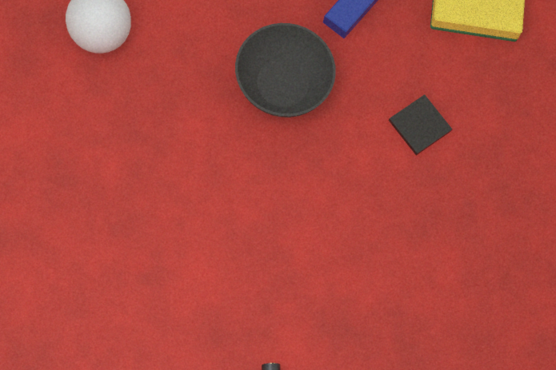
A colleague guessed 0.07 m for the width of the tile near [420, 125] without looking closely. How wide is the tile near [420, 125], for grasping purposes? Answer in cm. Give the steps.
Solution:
Depth: about 129.4 cm
Edges: (402, 138), (437, 111)
Size in the image = sqrt((437 - 402)^2 + (138 - 111)^2) = 44 px
Focal length: about 1080 px
Actual size = depth * size in the image / focal length = 129.4 * 44 / 1080 = 5.3 cm
